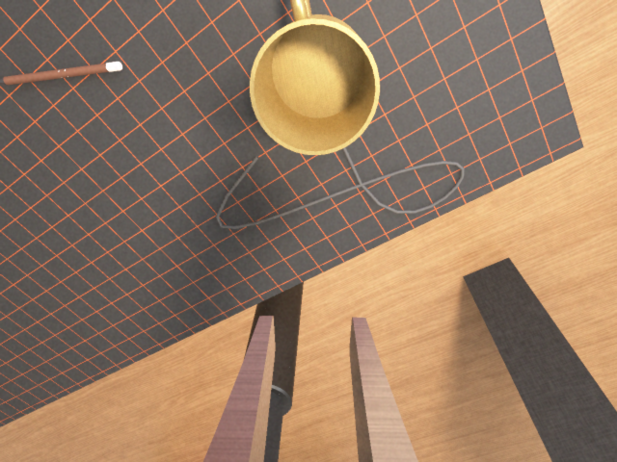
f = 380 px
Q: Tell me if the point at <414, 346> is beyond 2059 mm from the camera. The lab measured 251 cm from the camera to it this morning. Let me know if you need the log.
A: Yep.
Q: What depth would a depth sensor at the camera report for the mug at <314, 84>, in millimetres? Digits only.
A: 494
